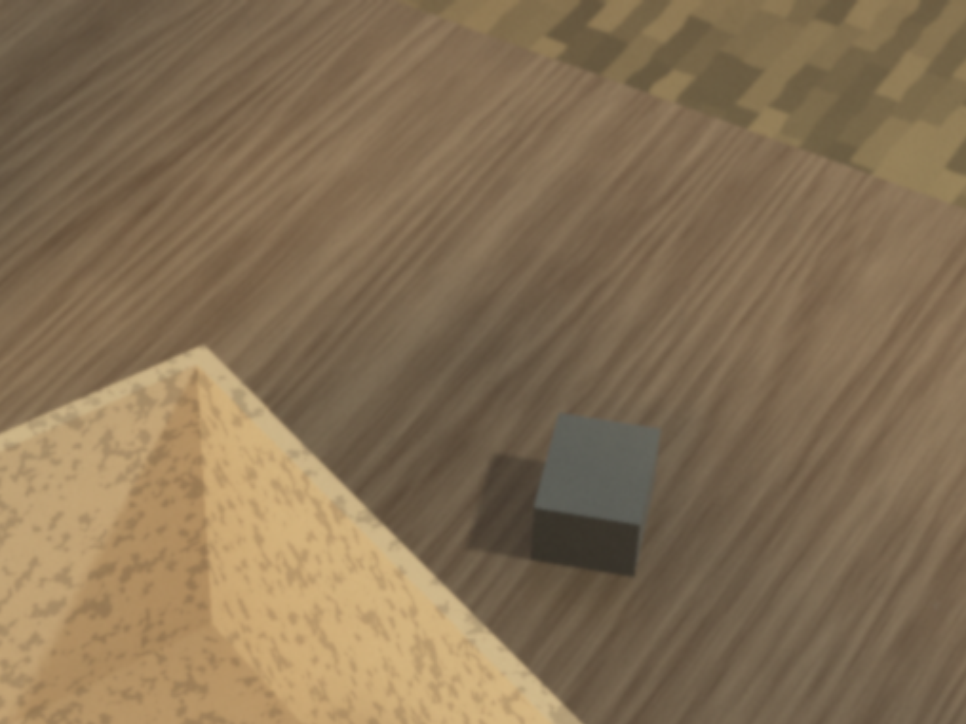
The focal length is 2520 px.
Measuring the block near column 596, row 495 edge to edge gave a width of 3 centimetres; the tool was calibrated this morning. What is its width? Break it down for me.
Real size = 3.0 cm (your figure)
So the width is 3.0 cm.
